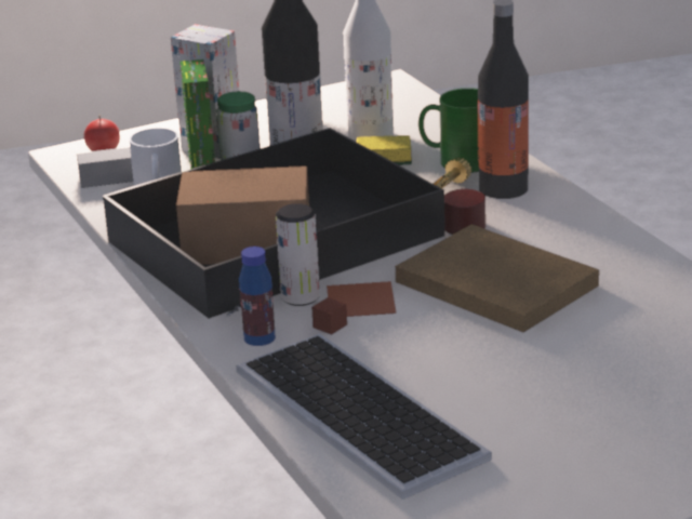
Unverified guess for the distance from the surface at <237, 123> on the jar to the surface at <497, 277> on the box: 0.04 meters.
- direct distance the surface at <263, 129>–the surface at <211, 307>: 0.65 meters
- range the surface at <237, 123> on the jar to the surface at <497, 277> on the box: 0.57 meters
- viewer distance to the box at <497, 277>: 2.39 meters
